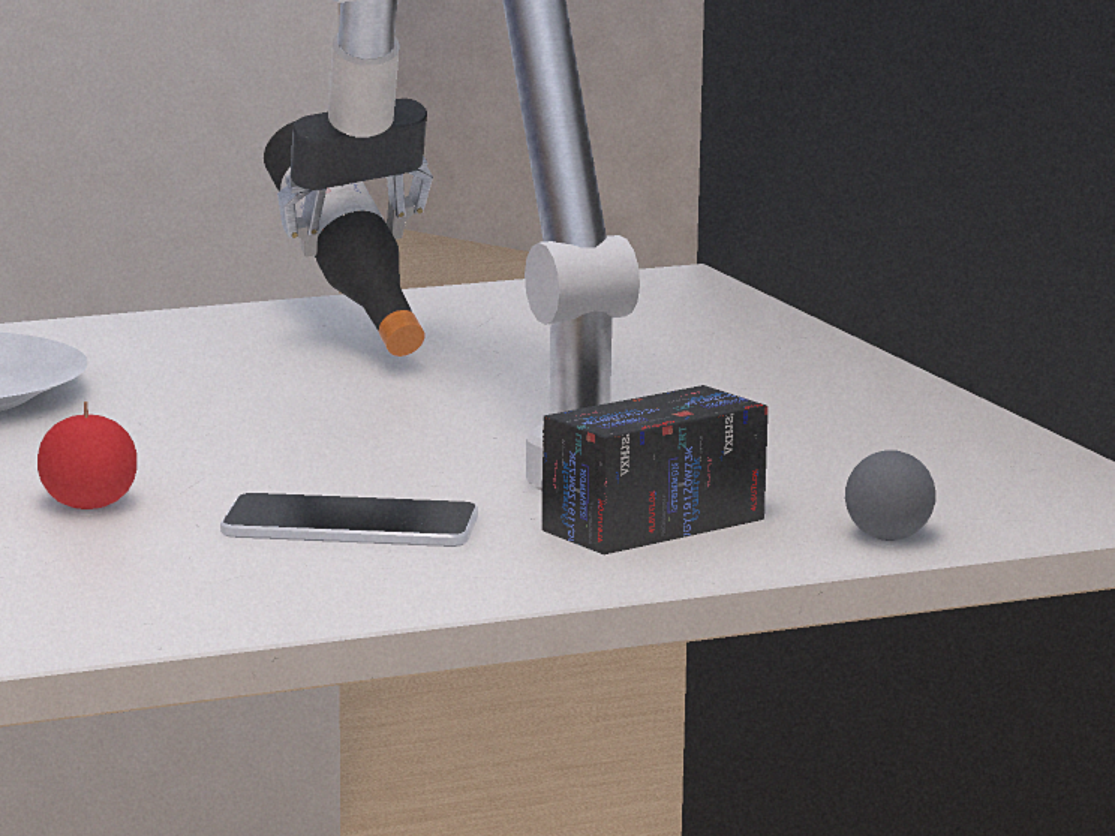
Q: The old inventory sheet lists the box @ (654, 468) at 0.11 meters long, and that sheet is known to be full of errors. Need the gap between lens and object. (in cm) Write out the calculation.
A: Real size ≈ 14.8 cm
Endpoints: (543, 490), (767, 448)
Apparent size = √((767 − 543)² + (490 − 448)²) = 228 px
Focal length ≈ 3600 px
Depth = focal length × real size ÷ apparent size = 3600 × 14.8 ÷ 228 = 233.7 cm
